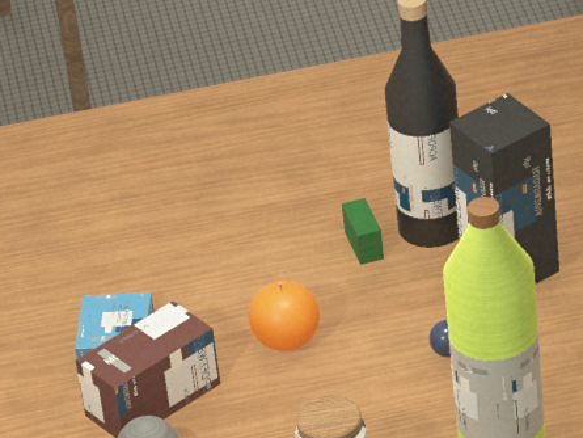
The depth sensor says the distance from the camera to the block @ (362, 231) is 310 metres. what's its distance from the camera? About 3.82 metres, going by the photo. Is 310 metres a typo?
